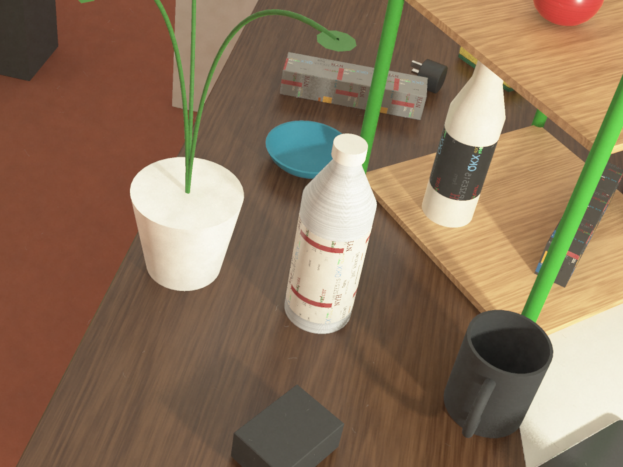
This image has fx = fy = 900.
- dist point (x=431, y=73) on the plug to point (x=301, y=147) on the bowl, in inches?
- 9.4 inches
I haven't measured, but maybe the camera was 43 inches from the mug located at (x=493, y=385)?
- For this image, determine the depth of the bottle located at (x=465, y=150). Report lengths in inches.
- 37.6 inches
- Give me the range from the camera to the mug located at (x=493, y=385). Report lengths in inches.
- 30.4 inches
